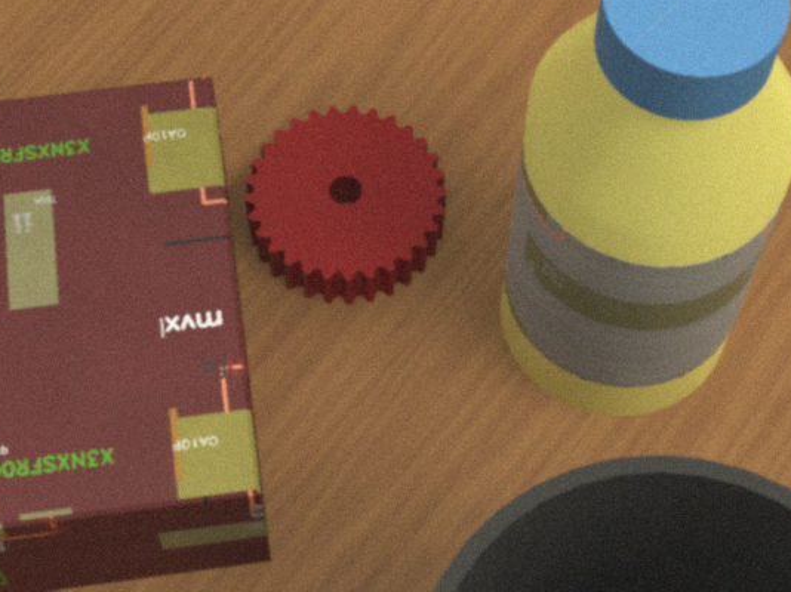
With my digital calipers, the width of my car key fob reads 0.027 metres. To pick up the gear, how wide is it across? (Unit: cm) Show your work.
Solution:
Depth ≈ 39.2 cm
Edge pixels: (246, 204), (445, 204)
Size in the image = 445 - 246 = 199 px
Focal length ≈ 1830 px
Real size = depth · size in the image / focal length = 39.2 · 199 / 1830 = 4.3 cm
